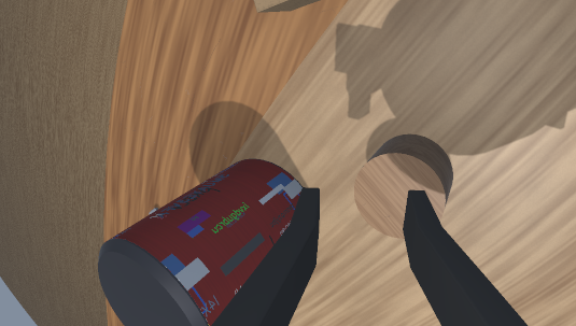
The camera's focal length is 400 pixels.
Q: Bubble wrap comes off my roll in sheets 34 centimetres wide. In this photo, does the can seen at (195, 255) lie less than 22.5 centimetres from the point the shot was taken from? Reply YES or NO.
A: YES
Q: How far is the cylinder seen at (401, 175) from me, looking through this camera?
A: ~16.9 centimetres
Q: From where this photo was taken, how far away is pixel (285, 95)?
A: ~21.6 centimetres
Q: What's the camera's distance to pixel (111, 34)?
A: ~134.9 centimetres
